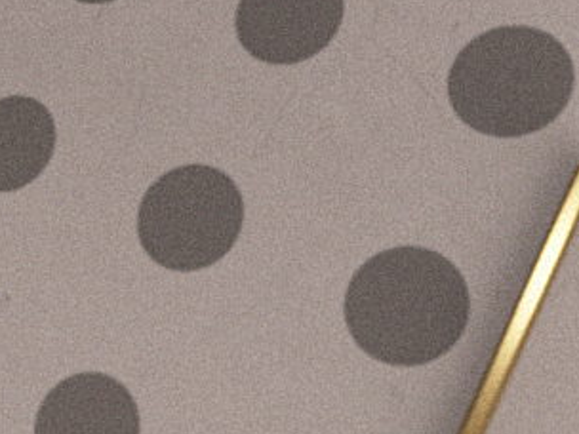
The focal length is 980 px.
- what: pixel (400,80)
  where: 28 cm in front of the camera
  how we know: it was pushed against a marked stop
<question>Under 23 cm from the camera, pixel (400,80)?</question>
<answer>nope</answer>
